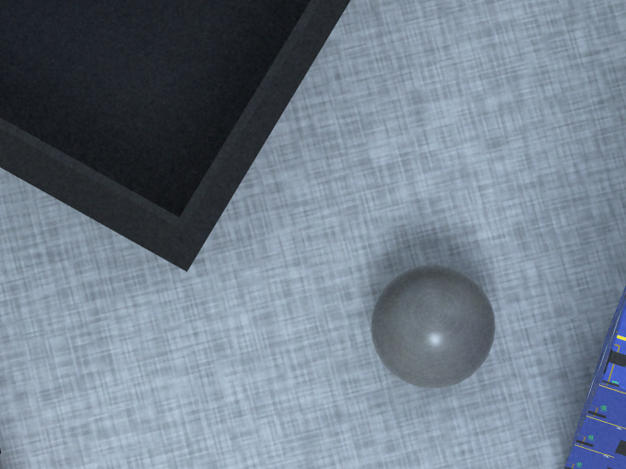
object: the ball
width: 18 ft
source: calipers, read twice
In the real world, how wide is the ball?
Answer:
That 18 ft doesn't fit this picture. I'd estimate 0.2 ft.
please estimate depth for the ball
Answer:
5.1 ft
